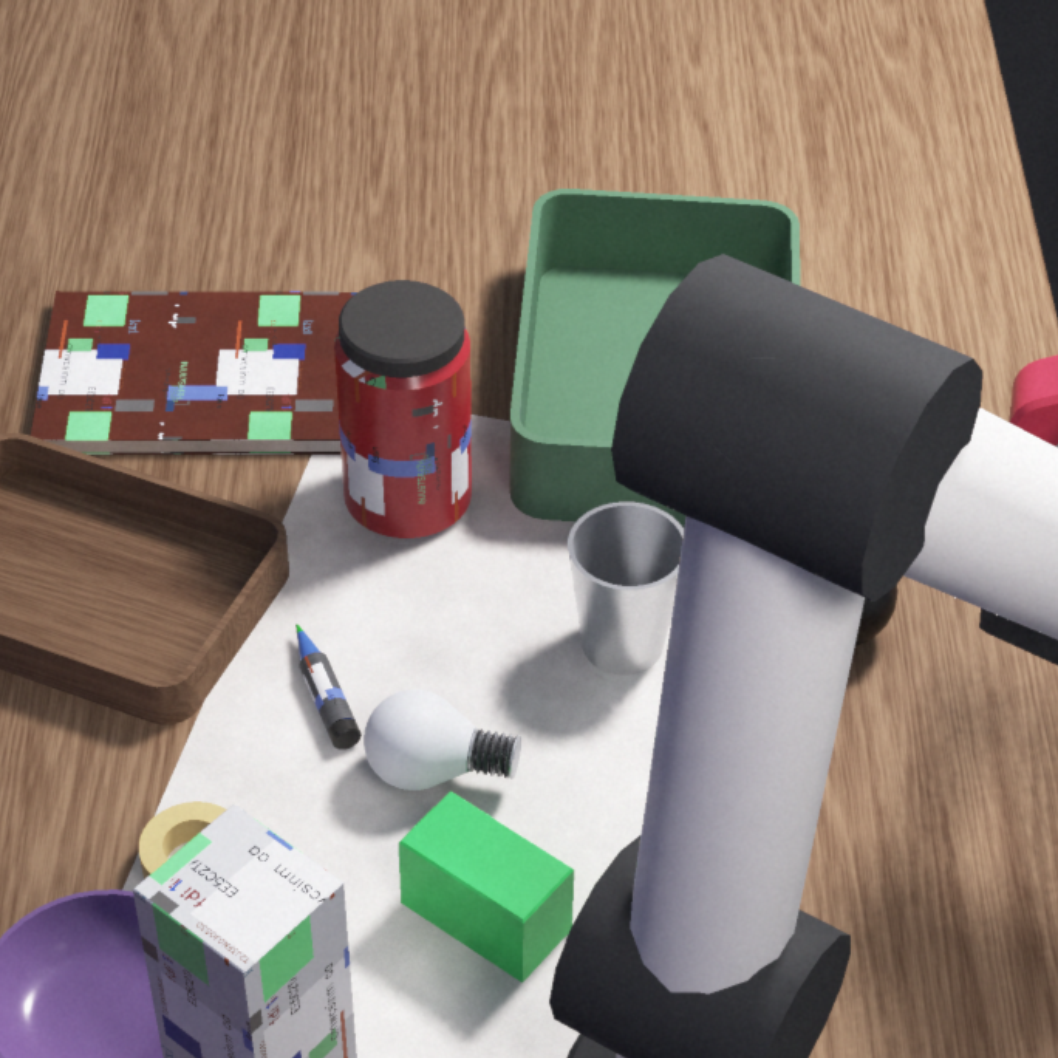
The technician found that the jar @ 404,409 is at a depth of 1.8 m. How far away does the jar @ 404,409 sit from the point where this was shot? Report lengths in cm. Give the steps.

Distance = 180.0 cm (from the question)
No estimate is needed, so the answer is 180.0 cm.
